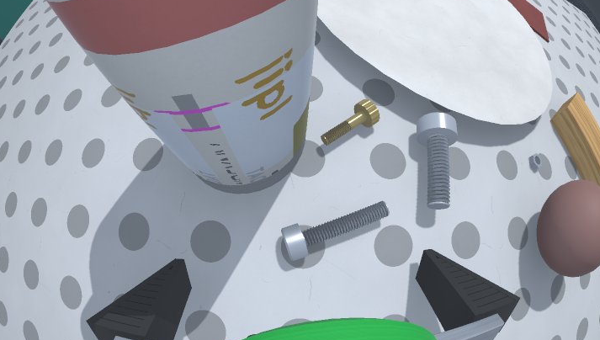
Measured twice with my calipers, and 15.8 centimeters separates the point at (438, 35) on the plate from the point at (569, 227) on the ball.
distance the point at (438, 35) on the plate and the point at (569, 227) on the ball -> You said it's 15.8 centimeters.
